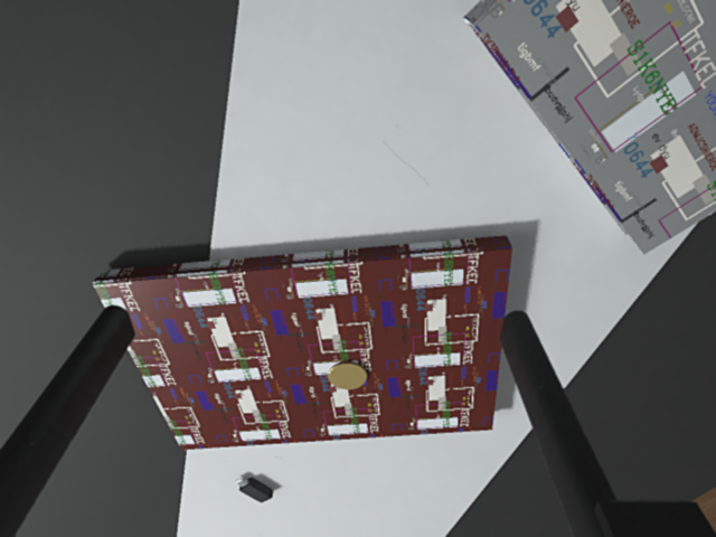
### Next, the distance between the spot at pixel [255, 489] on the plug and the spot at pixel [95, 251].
8.4 in

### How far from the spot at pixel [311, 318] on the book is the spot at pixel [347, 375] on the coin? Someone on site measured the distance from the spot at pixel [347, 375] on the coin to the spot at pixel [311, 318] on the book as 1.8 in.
1.8 in

